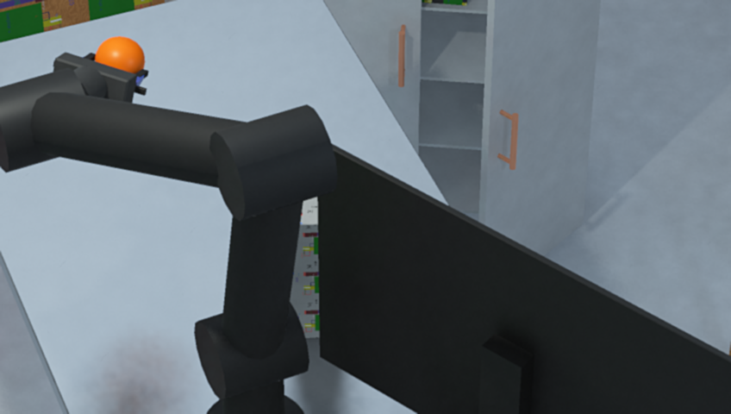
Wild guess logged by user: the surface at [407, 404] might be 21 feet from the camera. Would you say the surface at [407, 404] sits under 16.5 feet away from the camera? yes
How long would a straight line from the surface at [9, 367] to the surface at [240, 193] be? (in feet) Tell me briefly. As the crow flies, the surface at [9, 367] to the surface at [240, 193] is 6 feet.
